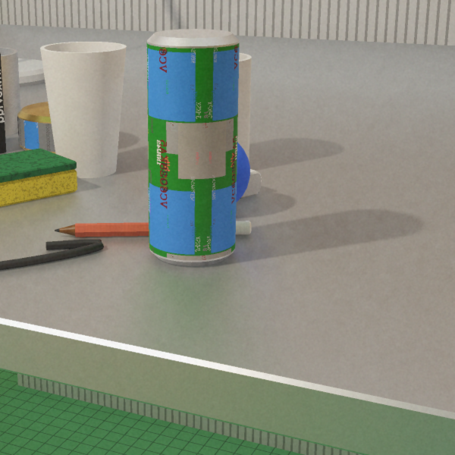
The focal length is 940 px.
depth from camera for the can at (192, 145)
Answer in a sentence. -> Seen from the camera, the can at (192, 145) lies at a depth of 0.532 m.
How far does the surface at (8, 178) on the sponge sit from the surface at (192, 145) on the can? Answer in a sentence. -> Going straight from the surface at (192, 145) on the can to the surface at (8, 178) on the sponge covers 0.19 m.
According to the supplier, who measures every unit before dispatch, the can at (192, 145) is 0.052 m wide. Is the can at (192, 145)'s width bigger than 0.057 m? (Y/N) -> N
